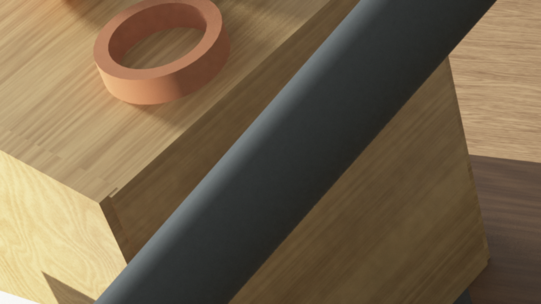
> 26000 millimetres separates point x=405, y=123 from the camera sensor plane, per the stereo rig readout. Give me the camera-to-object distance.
That 26000 millimetres doesn't fit this picture. I'd estimate 1200 millimetres.
